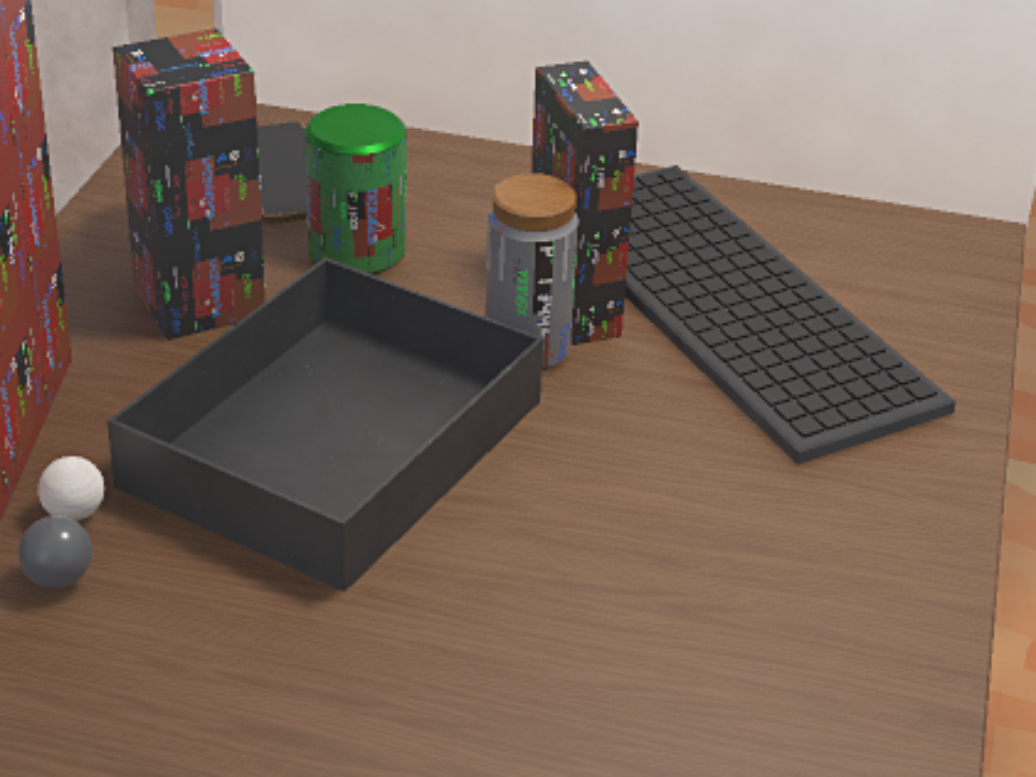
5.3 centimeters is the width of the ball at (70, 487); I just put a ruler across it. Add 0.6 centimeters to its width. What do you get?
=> 5.9 centimeters
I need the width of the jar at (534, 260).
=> 8.1 centimeters
